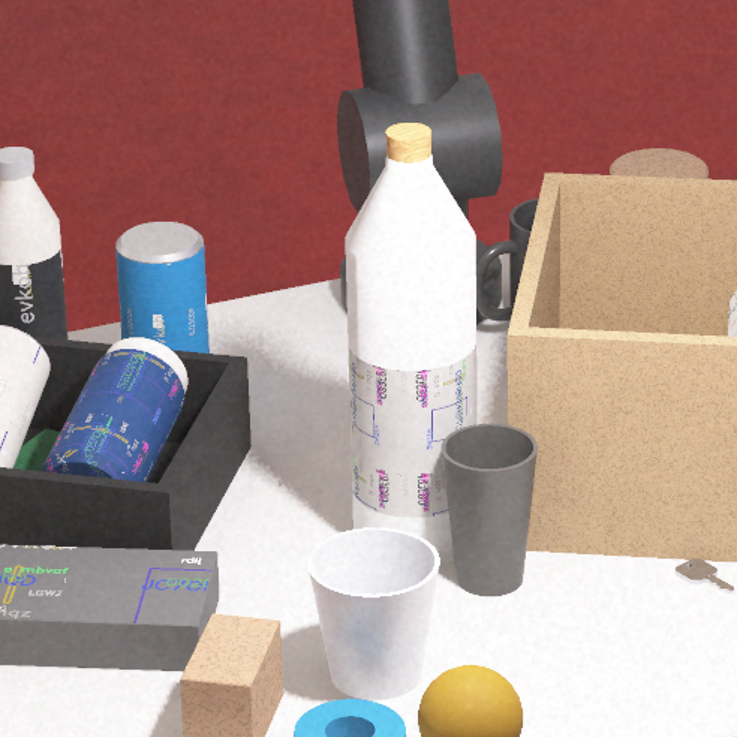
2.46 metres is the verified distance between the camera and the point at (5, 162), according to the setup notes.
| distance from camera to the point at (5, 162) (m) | 2.46 |
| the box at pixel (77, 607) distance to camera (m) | 2.21 |
